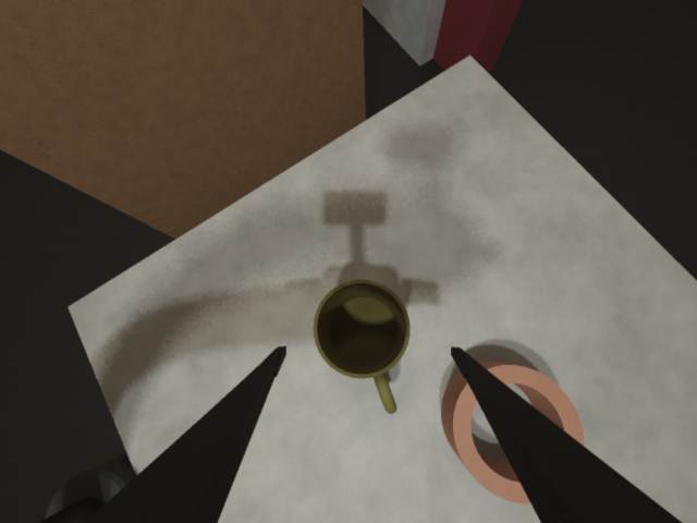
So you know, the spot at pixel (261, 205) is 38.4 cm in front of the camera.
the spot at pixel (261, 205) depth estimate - 38.4 cm.
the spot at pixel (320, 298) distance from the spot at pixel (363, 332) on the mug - 6.1 cm.
